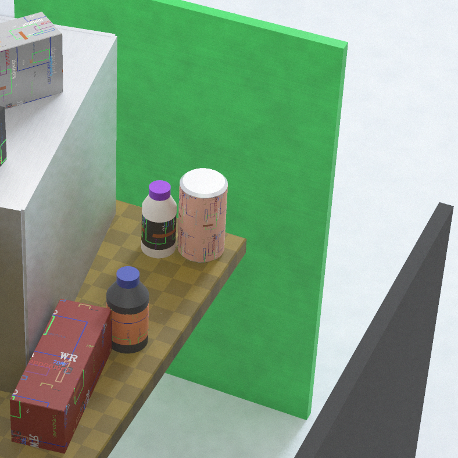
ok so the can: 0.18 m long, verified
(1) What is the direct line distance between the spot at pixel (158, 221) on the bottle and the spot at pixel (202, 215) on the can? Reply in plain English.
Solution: A string stretched from the spot at pixel (158, 221) on the bottle to the spot at pixel (202, 215) on the can would measure 0.09 m.
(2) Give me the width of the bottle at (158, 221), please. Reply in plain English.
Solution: The physical width of the bottle at (158, 221) comes out to 0.06 m.
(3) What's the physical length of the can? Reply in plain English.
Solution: Along its longest axis, the can measures 0.18 m.
